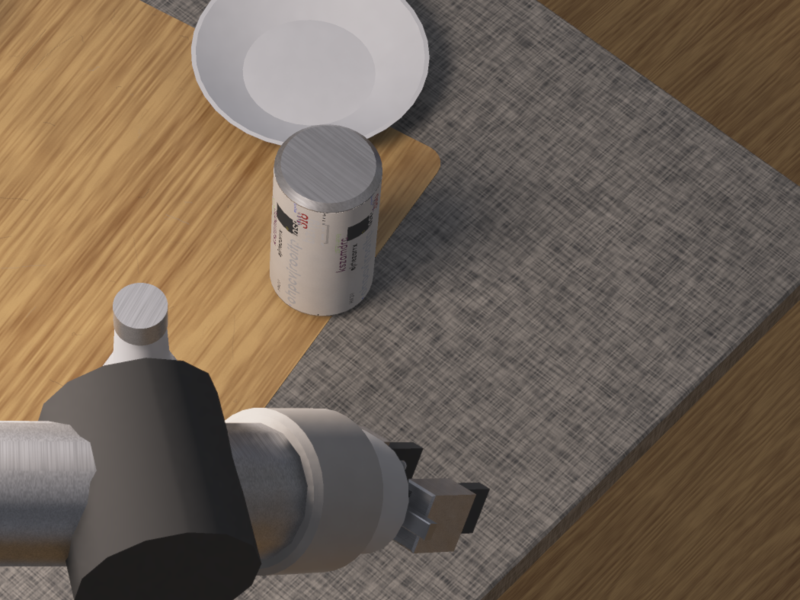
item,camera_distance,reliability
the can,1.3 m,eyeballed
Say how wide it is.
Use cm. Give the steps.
Depth ≈ 190.4 cm
Edge pixels: (272, 217), (377, 222)
Size in pixels = √((377 - 272)² + (222 - 217)²) = 105 px
Focal length ≈ 3110 px
Real size = depth · size in pixels / focal length = 190.4 · 105 / 3110 = 6.4 cm
